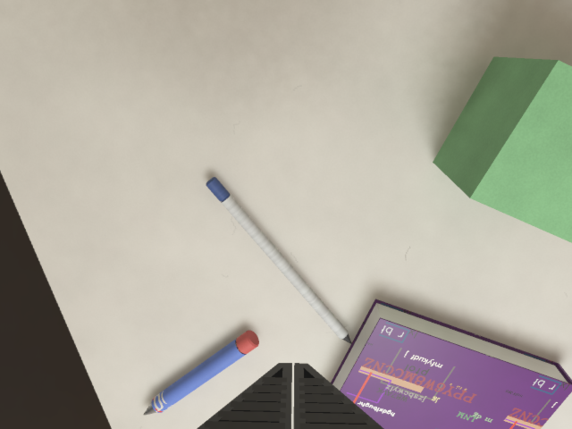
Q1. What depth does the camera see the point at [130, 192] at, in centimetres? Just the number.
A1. 24.5

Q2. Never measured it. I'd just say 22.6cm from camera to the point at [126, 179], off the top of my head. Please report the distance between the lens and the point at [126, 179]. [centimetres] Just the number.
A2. 24.2

